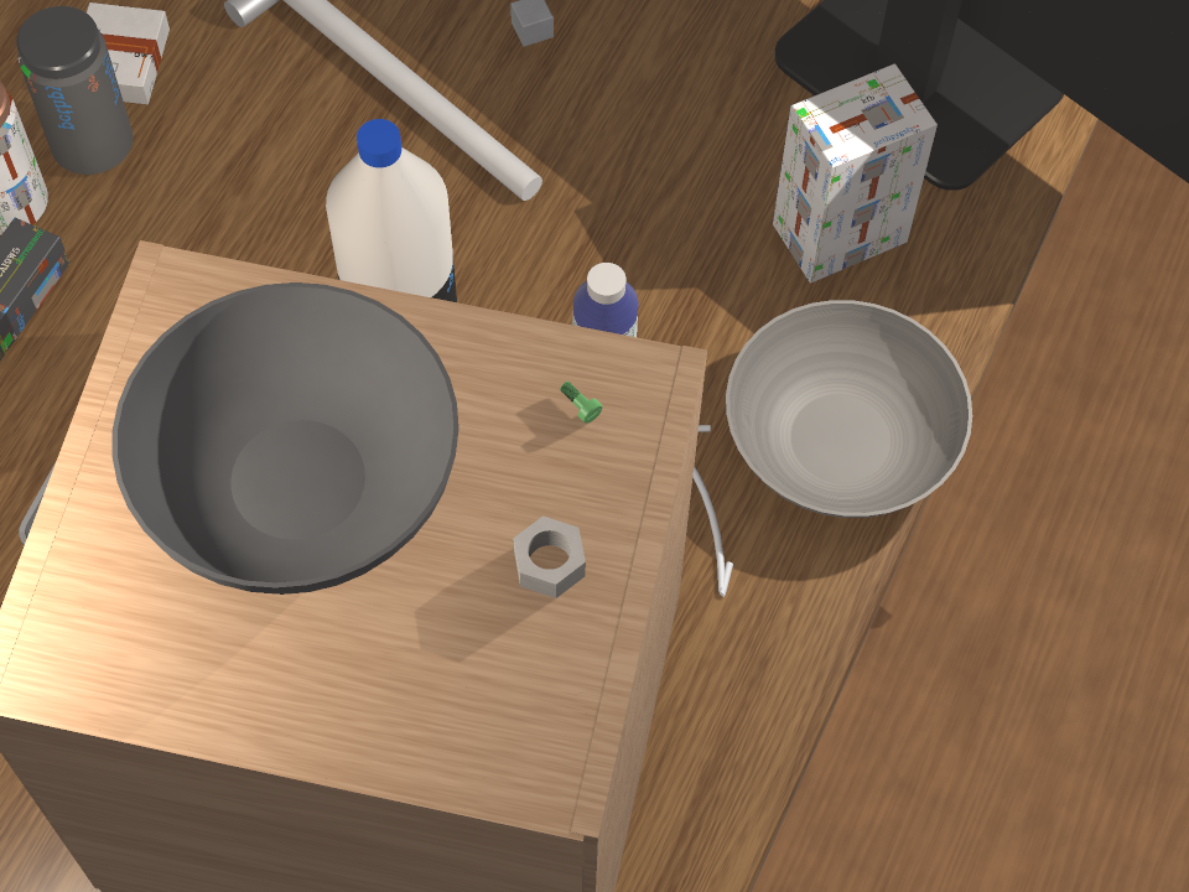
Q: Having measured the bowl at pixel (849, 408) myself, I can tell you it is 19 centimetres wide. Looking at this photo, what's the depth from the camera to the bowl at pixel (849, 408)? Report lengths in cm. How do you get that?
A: Real size ≈ 19.0 cm (your figure)
Opposite edges: (726, 408), (971, 408)
Size in the image = 971 - 726 = 245 px
Focal length ≈ 2130 px
Depth = focal length × real size / size in the image = 2130 × 19.0 / 245 = 165.2 cm
